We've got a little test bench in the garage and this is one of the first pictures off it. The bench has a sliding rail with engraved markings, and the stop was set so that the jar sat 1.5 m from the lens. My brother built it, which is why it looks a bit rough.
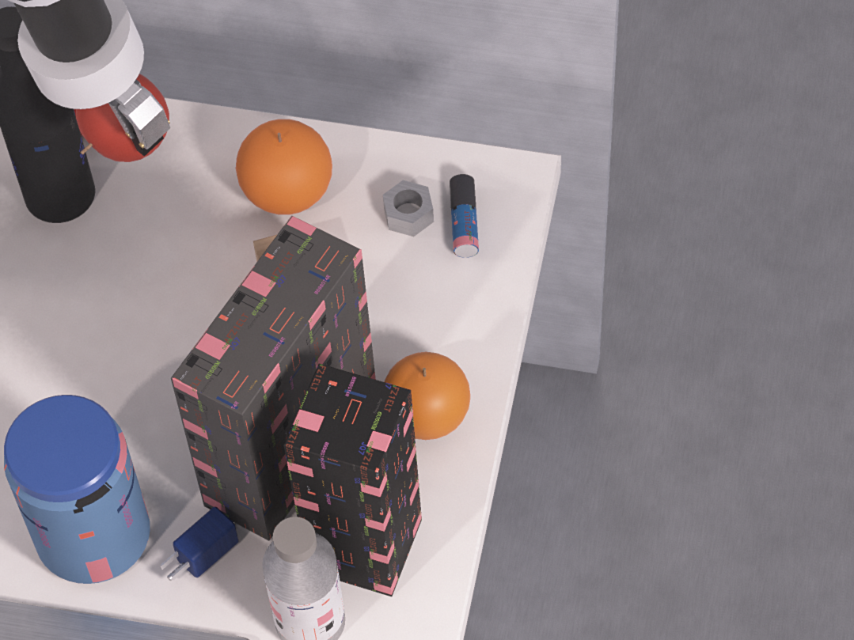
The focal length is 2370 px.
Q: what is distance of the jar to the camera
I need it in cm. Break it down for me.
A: Depth ~ 150.0 cm (given)
No estimate is needed, so the answer is 150.0 cm.
